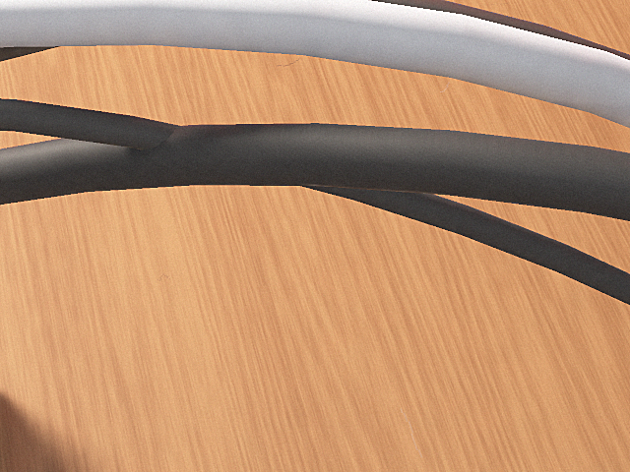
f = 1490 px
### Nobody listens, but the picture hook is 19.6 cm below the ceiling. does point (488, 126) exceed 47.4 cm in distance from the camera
Yes.

